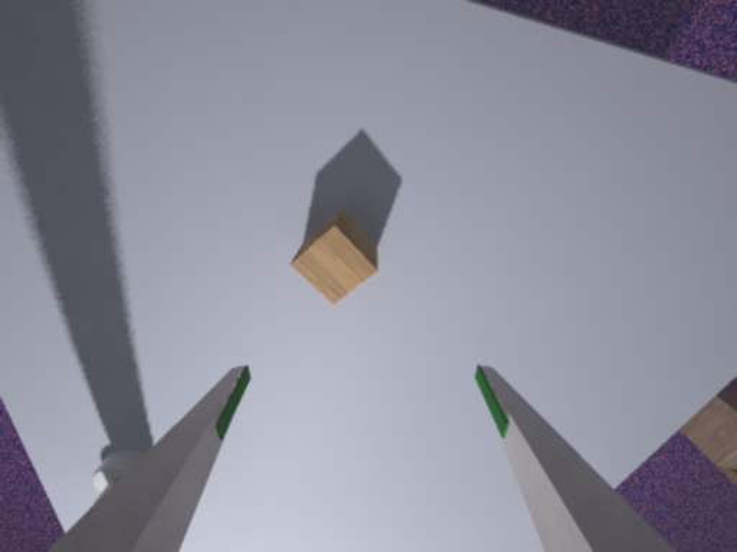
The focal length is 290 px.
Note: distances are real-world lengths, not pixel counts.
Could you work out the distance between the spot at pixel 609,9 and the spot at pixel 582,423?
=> Roughly 110.6 centimetres.
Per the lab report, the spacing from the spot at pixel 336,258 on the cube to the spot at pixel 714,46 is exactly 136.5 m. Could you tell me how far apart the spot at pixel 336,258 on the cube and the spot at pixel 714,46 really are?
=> About 136.5 centimetres, going by the photo. Is 136.5 m a typo?
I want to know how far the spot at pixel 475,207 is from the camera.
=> 21.9 centimetres.
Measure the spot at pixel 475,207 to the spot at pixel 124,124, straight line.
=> About 25 centimetres.
